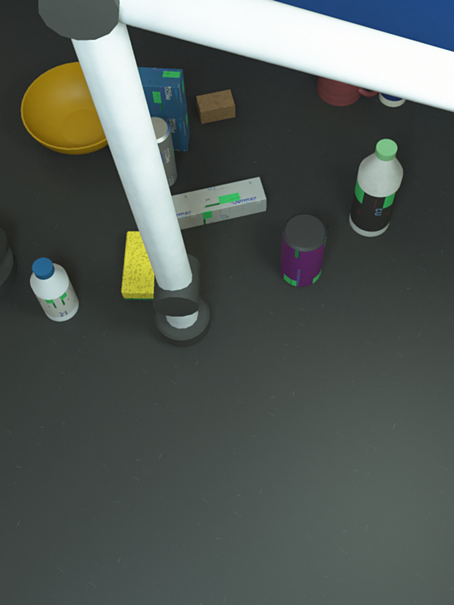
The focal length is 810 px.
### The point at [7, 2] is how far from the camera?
159 cm

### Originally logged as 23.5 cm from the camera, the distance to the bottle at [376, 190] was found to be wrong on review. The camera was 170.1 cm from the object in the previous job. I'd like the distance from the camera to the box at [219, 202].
132.7 cm

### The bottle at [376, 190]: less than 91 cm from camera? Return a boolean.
false

